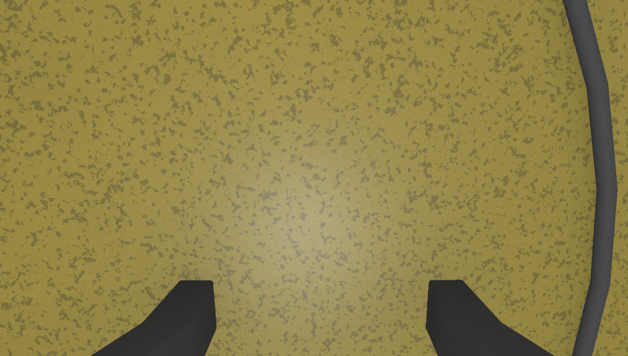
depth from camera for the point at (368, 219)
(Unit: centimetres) 10.5 centimetres.
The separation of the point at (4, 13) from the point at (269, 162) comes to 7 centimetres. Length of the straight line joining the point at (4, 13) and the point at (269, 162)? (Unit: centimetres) 7 centimetres.
